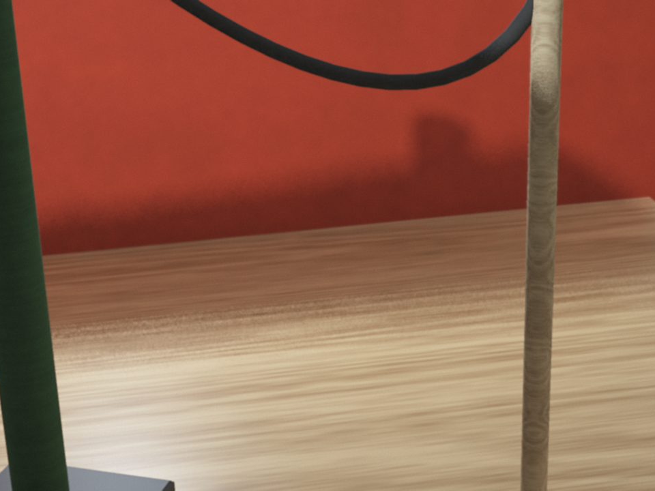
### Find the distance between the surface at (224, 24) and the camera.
around 562 millimeters

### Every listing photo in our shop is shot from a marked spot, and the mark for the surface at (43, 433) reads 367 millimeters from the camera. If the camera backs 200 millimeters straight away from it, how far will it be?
567 millimeters

